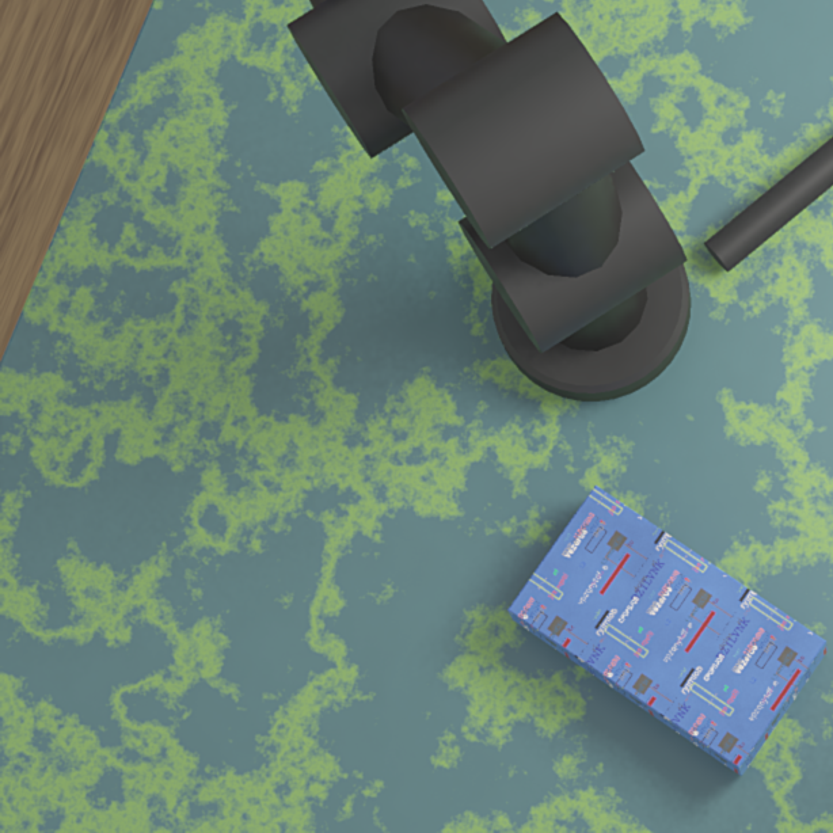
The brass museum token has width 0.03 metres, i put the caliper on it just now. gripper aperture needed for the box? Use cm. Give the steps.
Depth ≈ 300.6 cm
Opposite edges: (623, 695), (712, 565)
Apparent size = √((712 - 623)² + (695 - 565)²) = 158 px
Focal length ≈ 4850 px
Real size = depth × apparent size / focal length = 300.6 × 158 / 4850 = 9.8 cm
